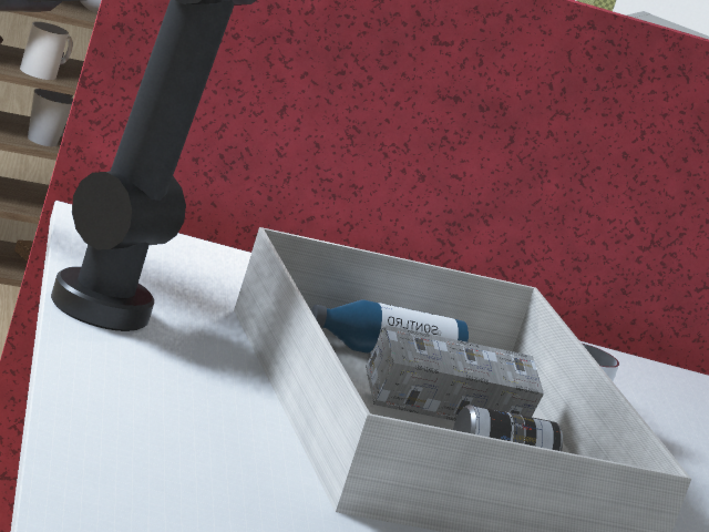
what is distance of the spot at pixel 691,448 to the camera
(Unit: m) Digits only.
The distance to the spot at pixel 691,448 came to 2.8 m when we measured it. 2.8
